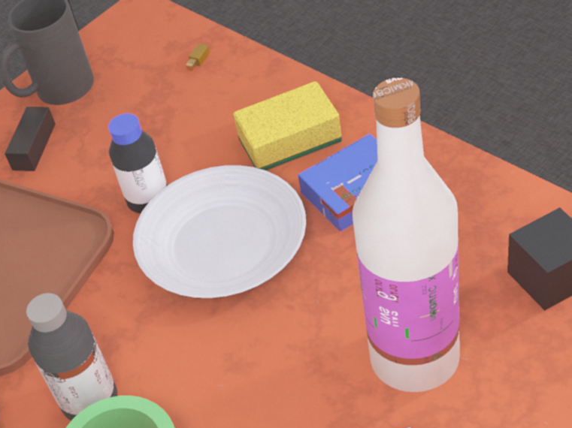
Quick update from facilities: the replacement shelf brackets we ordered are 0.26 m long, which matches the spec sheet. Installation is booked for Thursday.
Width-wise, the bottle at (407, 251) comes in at 0.07 m.
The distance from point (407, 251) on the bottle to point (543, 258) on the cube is 0.2 m.
